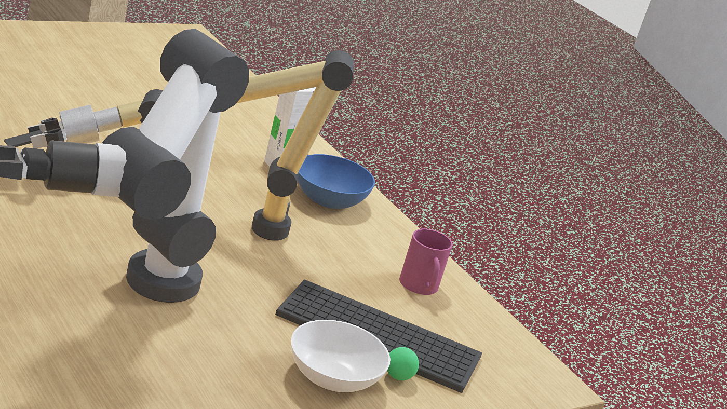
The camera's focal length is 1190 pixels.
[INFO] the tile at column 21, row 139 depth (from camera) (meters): 2.28
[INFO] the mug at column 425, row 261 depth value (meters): 2.27
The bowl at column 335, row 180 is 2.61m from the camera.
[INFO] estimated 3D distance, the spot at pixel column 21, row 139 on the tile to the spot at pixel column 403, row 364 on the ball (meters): 0.87
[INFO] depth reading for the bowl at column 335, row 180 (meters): 2.61
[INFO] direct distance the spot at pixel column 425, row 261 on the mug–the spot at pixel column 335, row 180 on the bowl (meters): 0.41
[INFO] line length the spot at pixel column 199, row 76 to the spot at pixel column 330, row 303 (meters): 0.52
